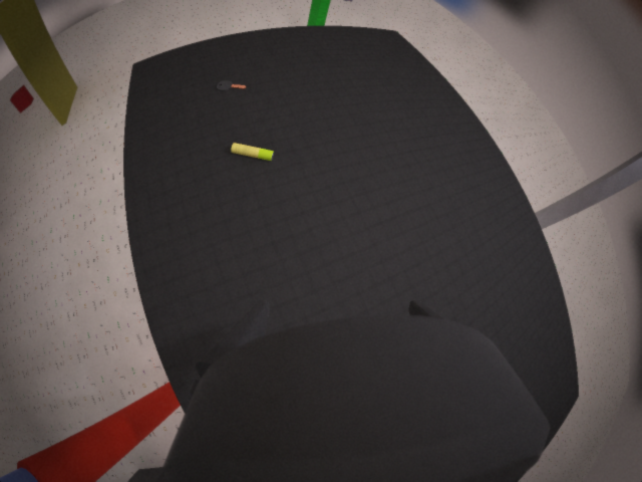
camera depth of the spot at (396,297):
22.6cm
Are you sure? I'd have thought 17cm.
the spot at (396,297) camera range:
22.6cm
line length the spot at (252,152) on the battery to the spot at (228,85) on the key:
12.7cm
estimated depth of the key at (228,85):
26.4cm
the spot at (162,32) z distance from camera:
133.3cm
